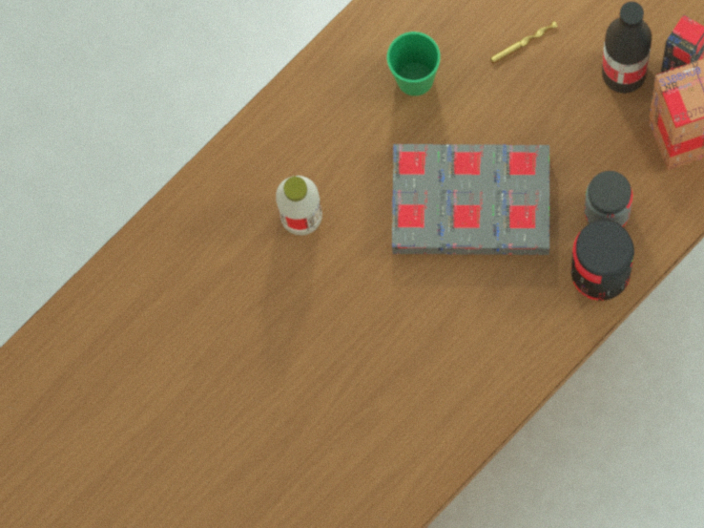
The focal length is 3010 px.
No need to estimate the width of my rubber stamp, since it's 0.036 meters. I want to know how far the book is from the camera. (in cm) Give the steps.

Physical span ≈ 20.2 cm
Edge pixels: (393, 199), (548, 199)
Span in the image = 548 - 393 = 155 px
Depth = focal length × physical span / span in the image = 3010 × 20.2 / 155 = 392.3 cm
